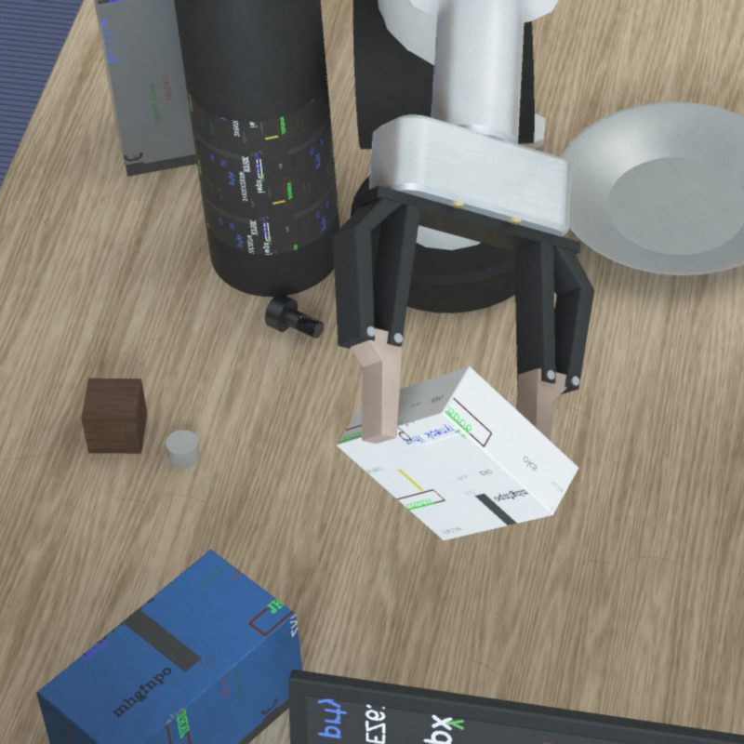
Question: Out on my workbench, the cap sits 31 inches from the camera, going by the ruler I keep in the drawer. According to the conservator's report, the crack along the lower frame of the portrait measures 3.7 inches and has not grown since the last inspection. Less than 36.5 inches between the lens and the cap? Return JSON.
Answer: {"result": true}

